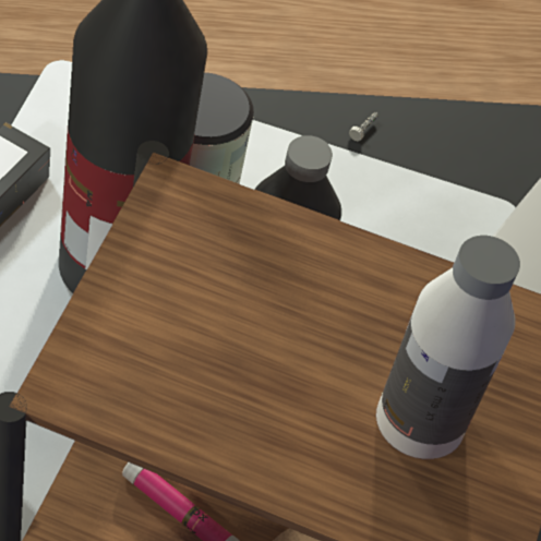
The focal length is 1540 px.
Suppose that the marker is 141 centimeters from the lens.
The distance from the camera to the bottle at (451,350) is 105.1 centimeters.
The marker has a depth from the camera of 141 centimeters.
